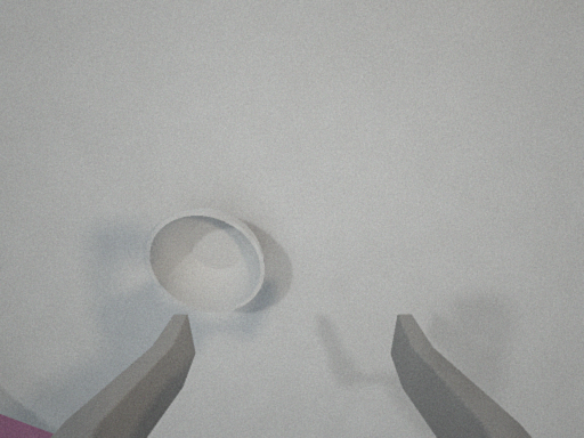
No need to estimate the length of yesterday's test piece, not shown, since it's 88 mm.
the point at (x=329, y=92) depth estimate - 199 mm.
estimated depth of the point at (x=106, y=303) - 286 mm.
